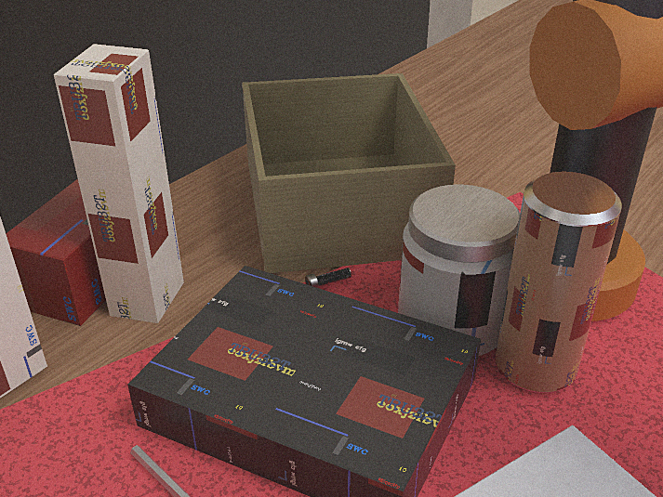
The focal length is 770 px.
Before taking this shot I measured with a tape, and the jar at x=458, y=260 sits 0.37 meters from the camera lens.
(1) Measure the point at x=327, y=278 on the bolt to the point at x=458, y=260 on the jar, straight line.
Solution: approximately 0.108 meters
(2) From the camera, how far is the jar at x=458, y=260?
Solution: 0.37 meters
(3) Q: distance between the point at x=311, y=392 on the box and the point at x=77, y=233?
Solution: approximately 0.168 meters
